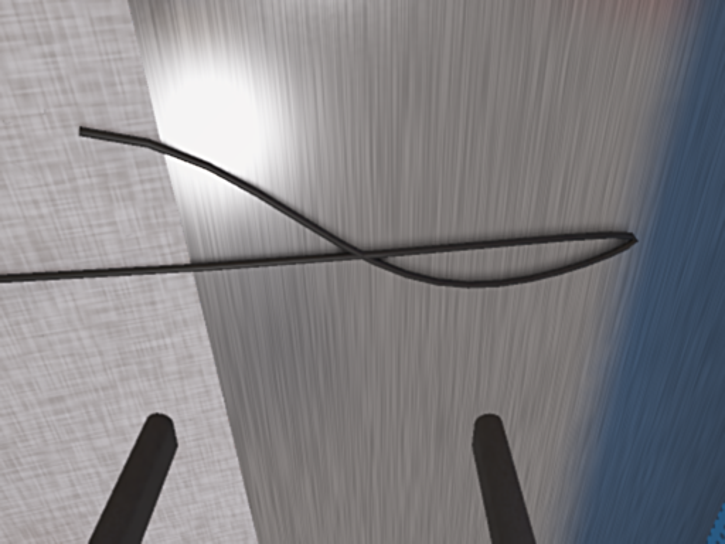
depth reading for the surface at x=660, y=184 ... 34.1cm
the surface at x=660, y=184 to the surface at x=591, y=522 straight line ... 31.1cm
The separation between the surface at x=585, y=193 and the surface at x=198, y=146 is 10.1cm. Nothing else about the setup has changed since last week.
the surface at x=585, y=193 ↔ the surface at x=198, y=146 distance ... 10.1cm
